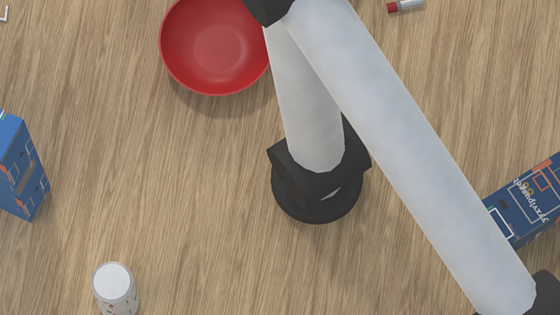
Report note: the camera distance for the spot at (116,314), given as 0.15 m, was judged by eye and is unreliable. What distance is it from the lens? 2.47 m or so.
